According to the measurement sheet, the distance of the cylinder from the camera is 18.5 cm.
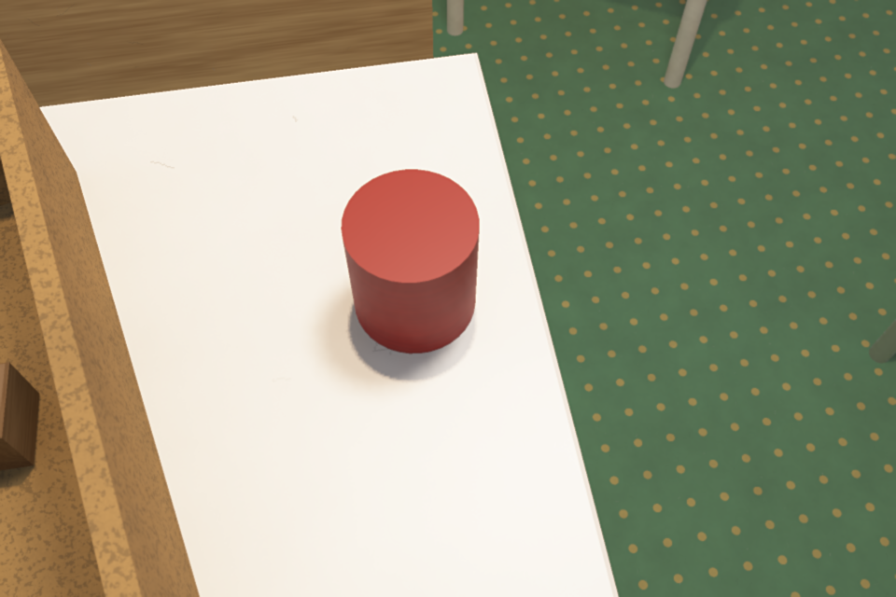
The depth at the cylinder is 18.5 cm.
